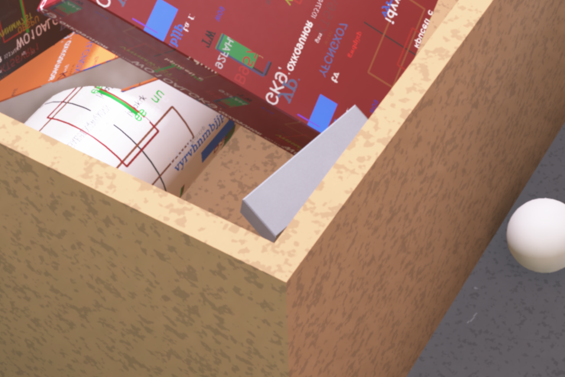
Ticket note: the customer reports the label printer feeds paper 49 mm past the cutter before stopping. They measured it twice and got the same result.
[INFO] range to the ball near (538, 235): 640 mm.
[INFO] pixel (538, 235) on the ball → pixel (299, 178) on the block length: 159 mm.
